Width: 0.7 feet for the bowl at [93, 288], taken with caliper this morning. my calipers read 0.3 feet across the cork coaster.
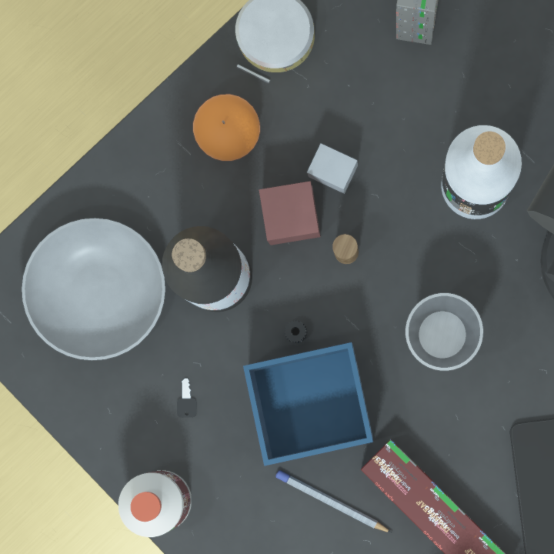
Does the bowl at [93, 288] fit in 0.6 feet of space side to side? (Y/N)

N

